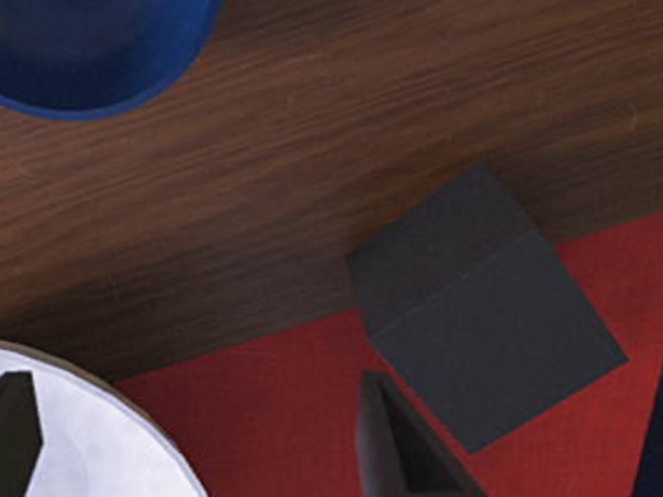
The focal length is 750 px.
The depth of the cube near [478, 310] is 22 cm.
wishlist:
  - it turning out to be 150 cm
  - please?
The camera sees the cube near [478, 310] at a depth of 22 cm.
